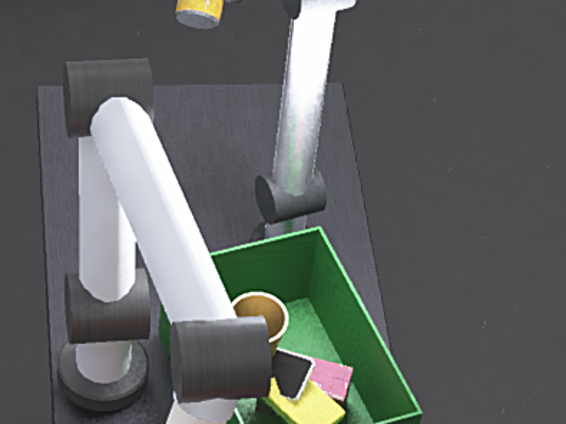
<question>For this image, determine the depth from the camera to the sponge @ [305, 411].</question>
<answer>332 cm</answer>
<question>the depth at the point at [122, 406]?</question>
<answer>342 cm</answer>
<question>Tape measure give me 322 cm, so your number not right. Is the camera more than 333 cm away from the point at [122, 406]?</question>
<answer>no</answer>
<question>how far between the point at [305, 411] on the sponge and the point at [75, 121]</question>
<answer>54 cm</answer>
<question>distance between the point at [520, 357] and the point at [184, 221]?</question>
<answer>150 cm</answer>
